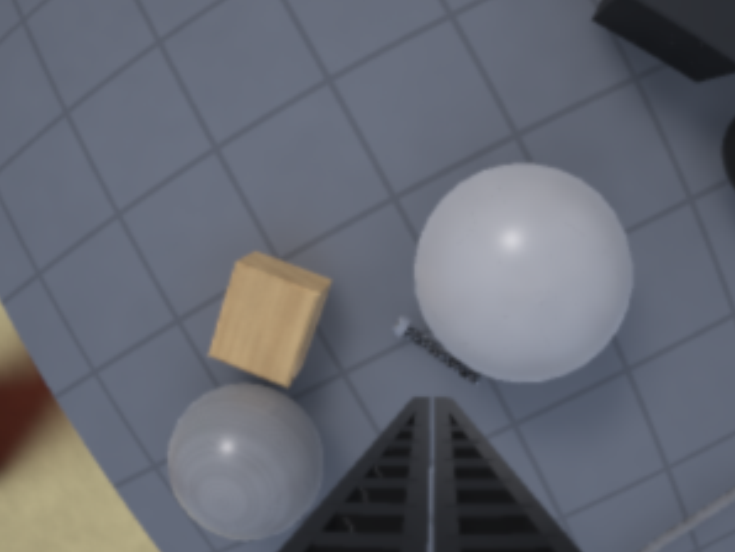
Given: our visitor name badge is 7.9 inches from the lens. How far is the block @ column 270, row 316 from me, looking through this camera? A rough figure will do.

Around 8 inches

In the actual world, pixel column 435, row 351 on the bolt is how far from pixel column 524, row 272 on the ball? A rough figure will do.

Around 3 inches

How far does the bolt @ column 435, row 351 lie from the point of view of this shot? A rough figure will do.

Around 9 inches

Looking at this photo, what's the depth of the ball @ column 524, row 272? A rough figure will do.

Around 6 inches

